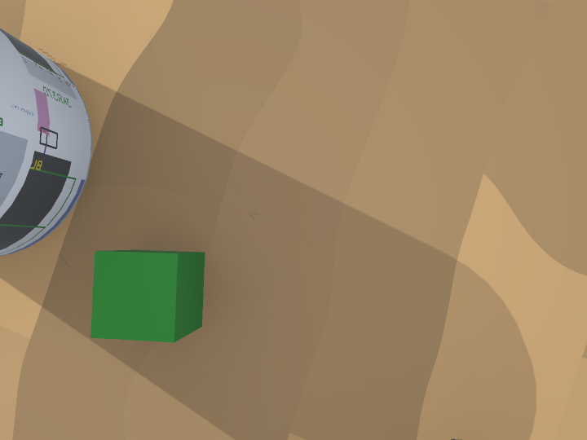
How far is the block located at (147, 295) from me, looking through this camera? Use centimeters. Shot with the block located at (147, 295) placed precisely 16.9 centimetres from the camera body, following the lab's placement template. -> 16.9 centimetres
